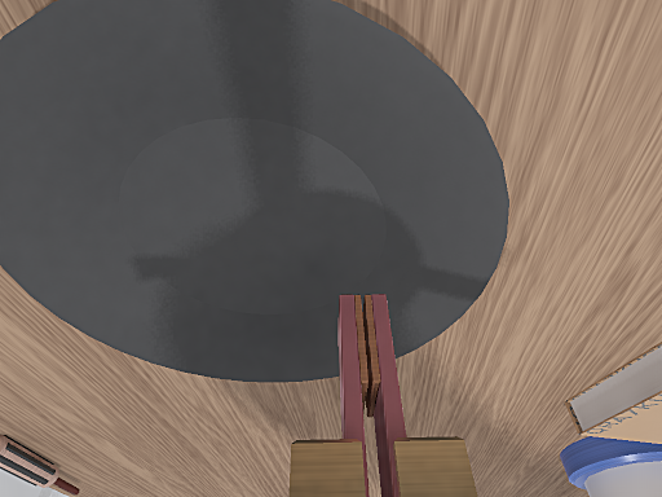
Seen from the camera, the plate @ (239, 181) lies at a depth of 12.3 cm.
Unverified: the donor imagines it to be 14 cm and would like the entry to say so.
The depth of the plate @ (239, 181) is 12.3 cm.
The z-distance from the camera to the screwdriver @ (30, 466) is 29.5 cm.
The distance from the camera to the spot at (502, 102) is 11 cm.
